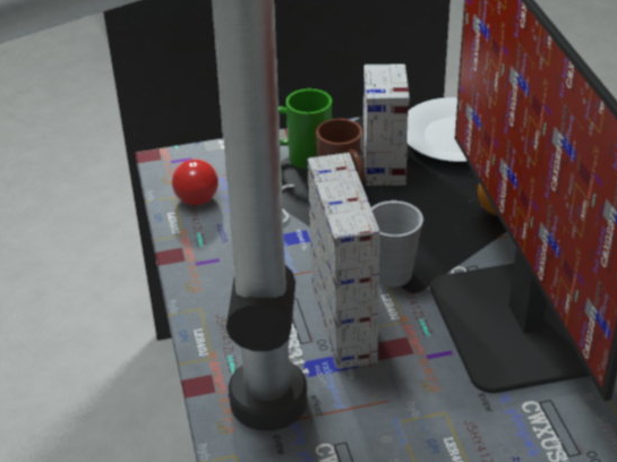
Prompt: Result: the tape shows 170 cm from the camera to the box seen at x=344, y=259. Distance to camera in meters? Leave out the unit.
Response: 1.7

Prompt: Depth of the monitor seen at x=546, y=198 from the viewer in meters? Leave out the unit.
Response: 1.65

